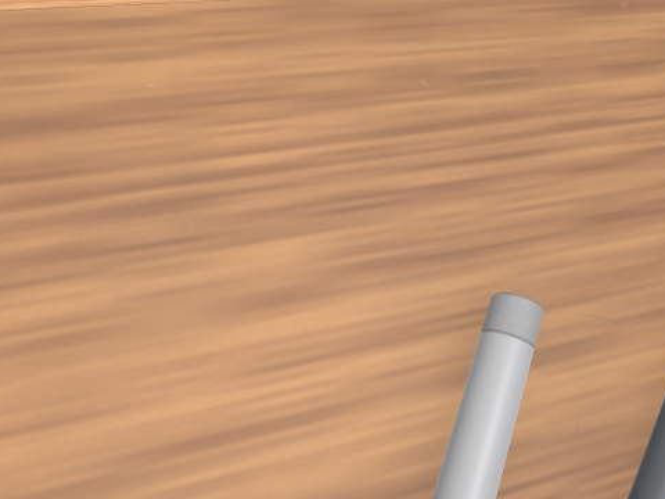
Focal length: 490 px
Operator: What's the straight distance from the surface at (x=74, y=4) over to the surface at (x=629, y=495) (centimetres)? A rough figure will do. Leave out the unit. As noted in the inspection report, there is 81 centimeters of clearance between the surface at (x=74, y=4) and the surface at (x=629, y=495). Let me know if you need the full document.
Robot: 81
